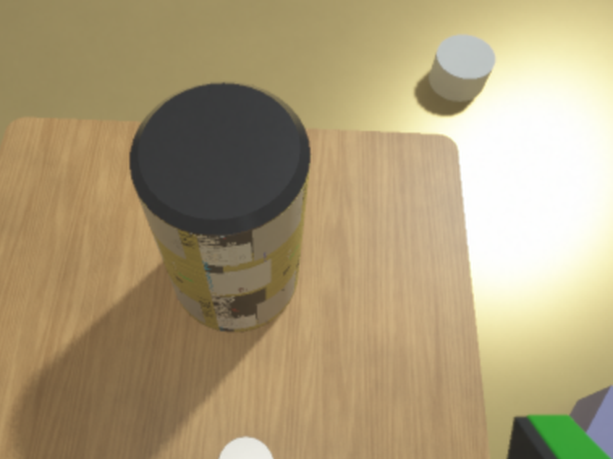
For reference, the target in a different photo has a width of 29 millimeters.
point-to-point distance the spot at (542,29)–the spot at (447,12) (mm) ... 60
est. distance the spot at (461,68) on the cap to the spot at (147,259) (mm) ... 209
